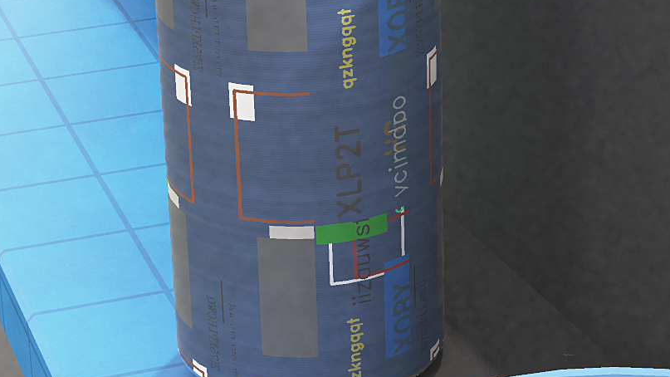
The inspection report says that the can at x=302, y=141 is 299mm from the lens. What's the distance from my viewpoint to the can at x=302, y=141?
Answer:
It's 299mm away.
